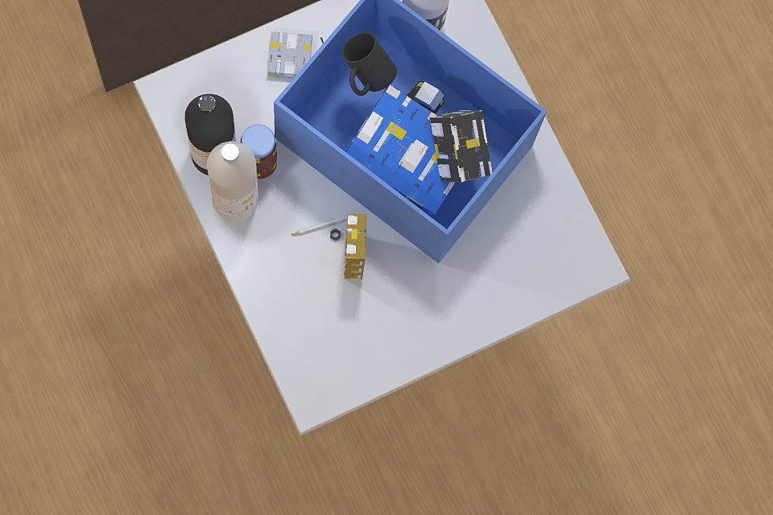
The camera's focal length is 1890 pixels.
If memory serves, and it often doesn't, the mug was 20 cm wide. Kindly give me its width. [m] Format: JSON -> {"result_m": 0.07}
